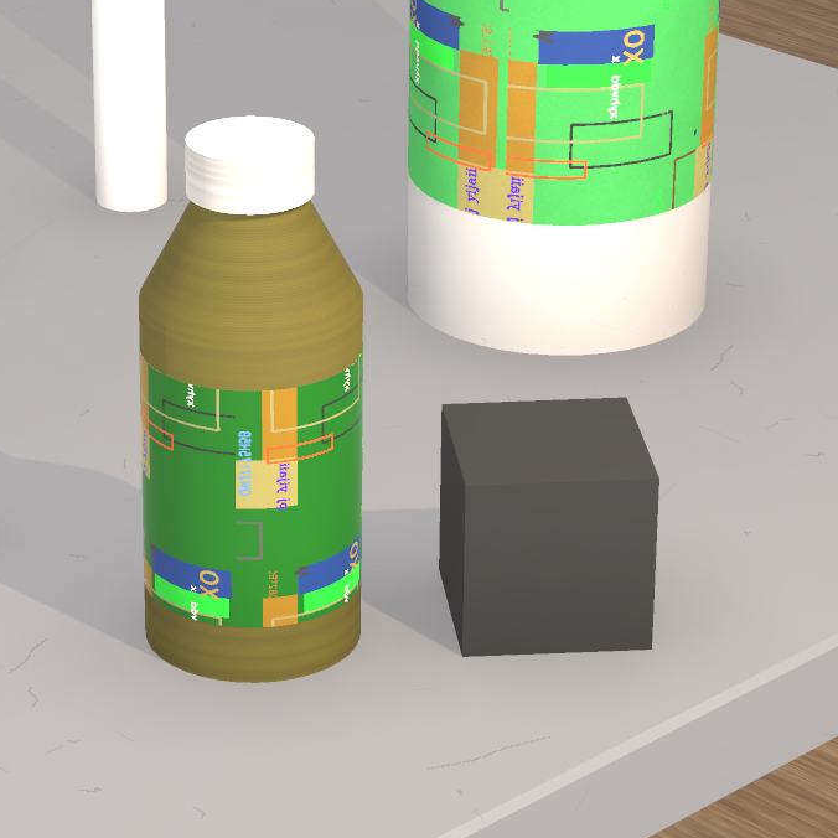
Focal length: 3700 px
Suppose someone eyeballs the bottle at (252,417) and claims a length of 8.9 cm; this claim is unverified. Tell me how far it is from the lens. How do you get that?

Physical size ≈ 13.6 cm
Edge pixels: (251, 117), (251, 682)
Size in the image = 682 - 117 = 565 px
Distance = focal length · physical size / size in the image = 3700 · 13.6 / 565 = 89.1 cm
